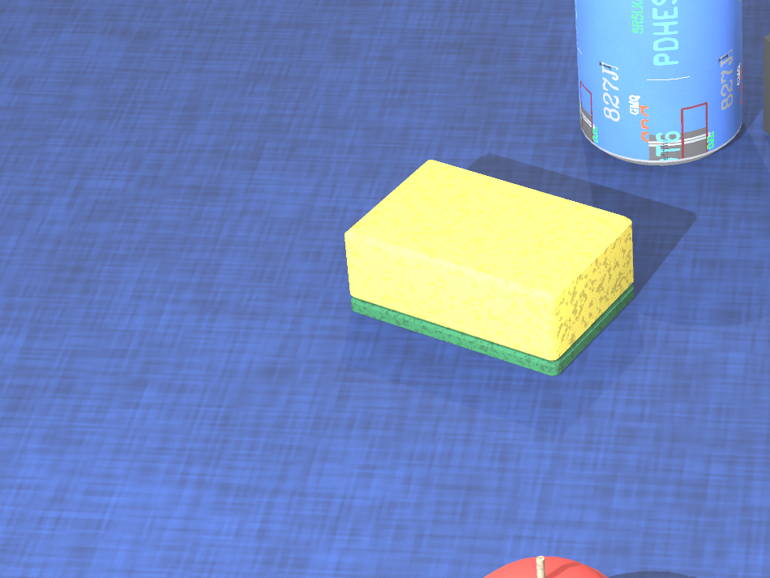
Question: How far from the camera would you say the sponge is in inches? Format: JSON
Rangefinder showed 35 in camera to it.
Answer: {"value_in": 35}

